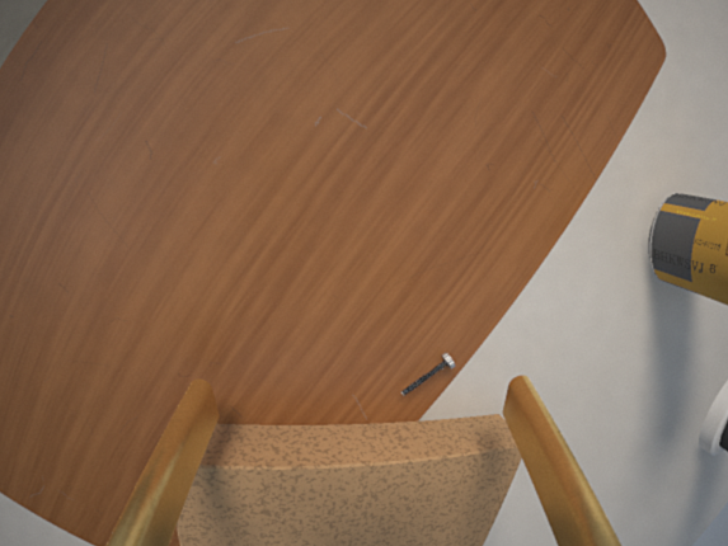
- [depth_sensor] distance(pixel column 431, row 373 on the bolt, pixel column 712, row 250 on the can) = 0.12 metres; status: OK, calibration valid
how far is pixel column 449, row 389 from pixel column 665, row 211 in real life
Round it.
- It comes to 0.12 metres.
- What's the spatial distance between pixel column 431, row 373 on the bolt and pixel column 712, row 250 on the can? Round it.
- Using the given value, 0.12 metres.
